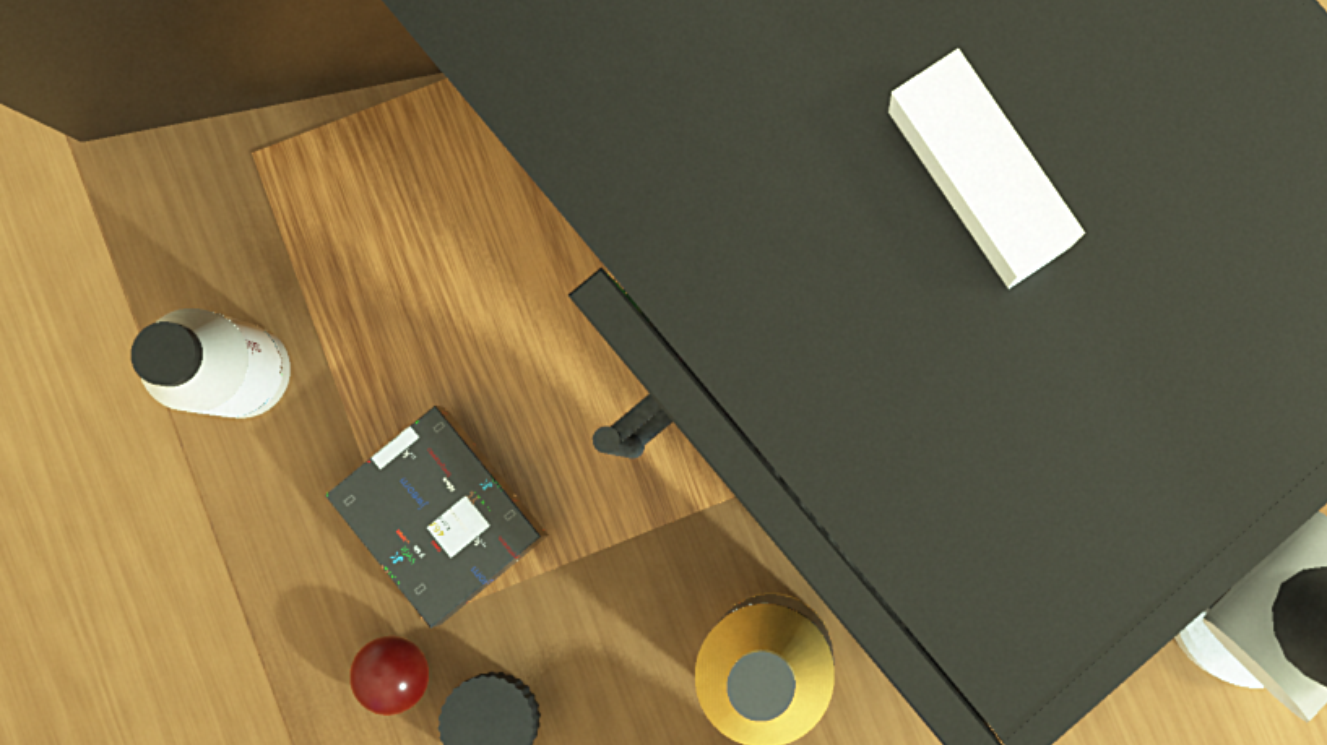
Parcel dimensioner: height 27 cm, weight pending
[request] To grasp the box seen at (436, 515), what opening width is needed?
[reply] 7.4 cm
